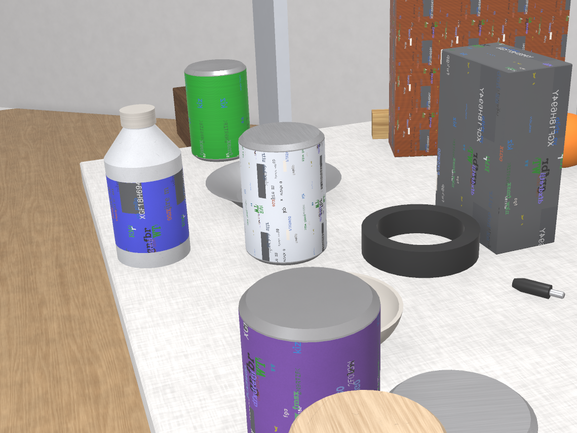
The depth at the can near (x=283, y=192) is 65.4 cm.
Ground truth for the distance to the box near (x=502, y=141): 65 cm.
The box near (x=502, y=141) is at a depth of 65 cm.
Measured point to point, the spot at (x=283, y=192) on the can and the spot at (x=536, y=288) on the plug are 21.5 cm apart.
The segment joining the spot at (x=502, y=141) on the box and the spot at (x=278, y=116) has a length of 273.6 cm.
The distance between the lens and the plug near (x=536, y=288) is 61.5 cm.
